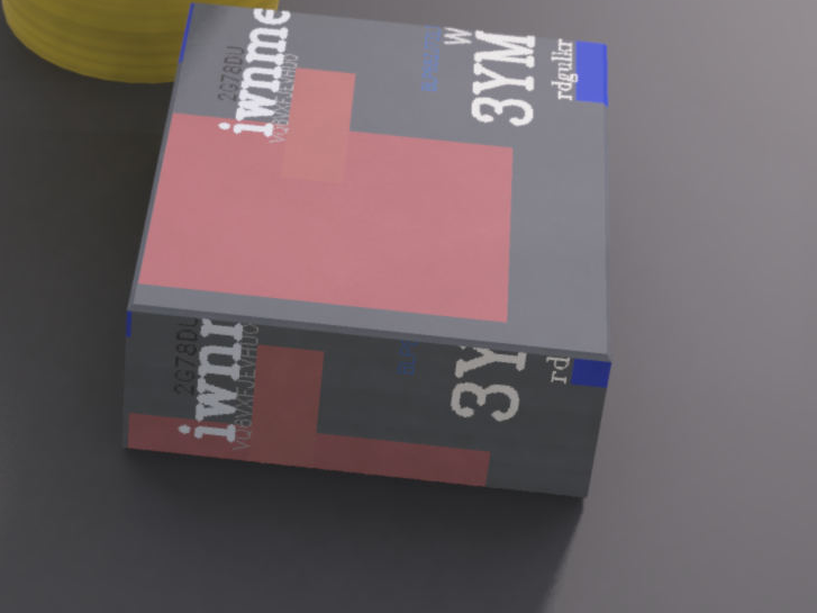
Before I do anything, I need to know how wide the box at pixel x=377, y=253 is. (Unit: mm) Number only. 72
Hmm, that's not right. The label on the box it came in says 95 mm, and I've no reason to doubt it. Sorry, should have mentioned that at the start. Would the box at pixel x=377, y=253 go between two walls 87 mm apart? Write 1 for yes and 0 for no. 0
